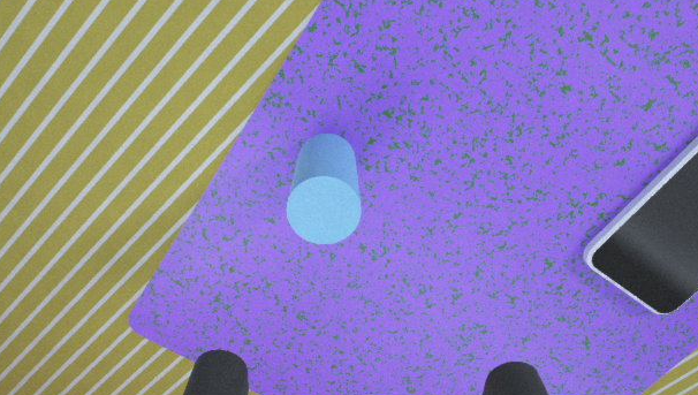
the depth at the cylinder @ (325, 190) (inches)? 8.1 in
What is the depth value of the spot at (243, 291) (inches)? 11.9 in
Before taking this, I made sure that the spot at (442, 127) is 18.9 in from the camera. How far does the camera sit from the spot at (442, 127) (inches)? 18.9 in
